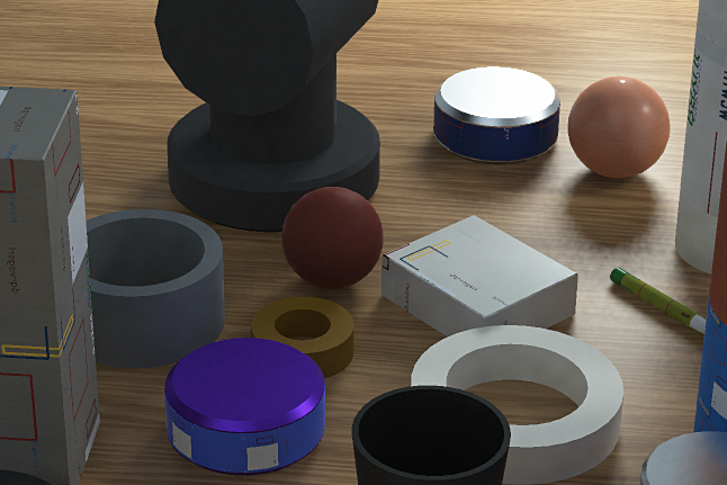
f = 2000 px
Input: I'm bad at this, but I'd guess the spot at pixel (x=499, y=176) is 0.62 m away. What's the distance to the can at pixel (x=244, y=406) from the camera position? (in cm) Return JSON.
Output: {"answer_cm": 103.9}
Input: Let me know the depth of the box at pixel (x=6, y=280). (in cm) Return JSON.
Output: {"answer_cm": 95.5}
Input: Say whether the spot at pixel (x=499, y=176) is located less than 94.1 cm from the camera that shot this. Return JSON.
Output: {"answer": false}
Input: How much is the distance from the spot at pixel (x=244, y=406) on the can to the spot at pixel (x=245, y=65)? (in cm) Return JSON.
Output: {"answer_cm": 25.8}
